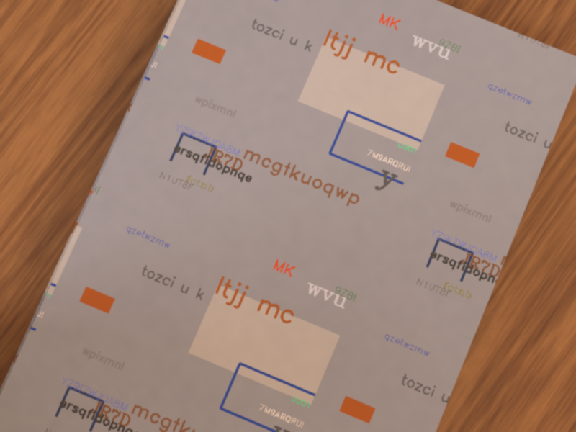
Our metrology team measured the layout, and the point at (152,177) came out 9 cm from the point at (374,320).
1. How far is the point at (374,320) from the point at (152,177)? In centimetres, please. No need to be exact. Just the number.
9
